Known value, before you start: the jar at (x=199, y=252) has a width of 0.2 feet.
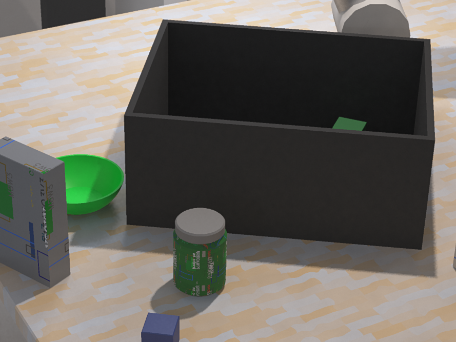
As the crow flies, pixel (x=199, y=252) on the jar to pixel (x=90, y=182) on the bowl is 0.9 feet.
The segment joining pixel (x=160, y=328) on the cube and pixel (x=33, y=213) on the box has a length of 0.7 feet.
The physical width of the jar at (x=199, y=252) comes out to 0.2 feet.
